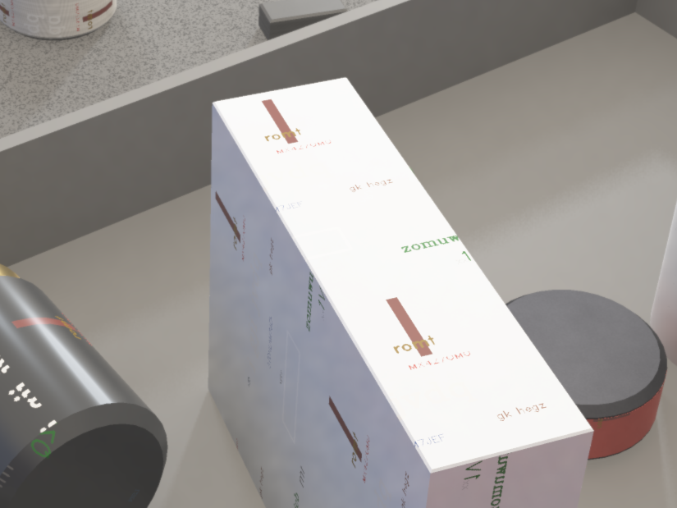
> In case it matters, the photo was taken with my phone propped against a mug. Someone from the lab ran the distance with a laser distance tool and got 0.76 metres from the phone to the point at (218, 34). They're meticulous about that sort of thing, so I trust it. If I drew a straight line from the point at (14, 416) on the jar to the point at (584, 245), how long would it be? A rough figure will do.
0.25 metres.
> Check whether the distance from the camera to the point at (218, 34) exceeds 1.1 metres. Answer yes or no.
No.
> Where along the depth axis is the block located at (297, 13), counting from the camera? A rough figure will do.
0.75 metres.
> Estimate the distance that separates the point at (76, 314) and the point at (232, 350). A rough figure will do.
0.09 metres.
